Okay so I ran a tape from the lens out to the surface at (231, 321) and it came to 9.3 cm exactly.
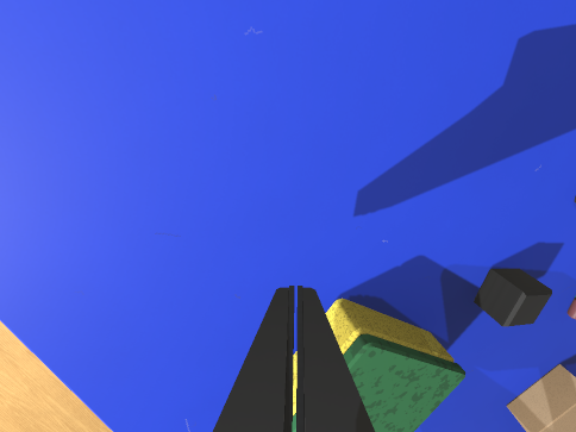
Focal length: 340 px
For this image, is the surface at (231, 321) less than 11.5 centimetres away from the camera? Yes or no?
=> Yes
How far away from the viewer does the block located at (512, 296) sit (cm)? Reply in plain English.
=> The camera is 11 centimetres from the block located at (512, 296).
